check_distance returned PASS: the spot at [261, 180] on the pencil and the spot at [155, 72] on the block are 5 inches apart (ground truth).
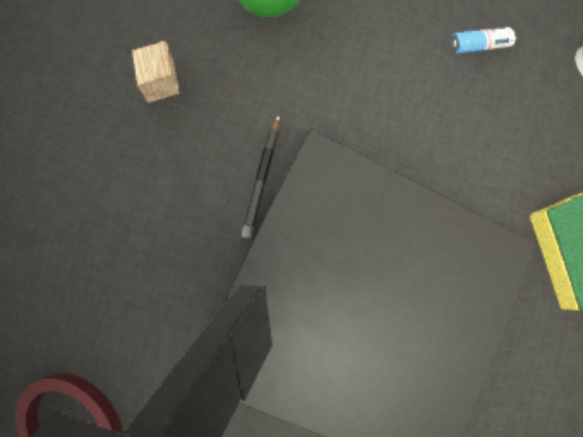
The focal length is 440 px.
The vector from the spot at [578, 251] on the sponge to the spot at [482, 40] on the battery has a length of 9.1 inches.
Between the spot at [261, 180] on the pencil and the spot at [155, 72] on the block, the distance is 5 inches.
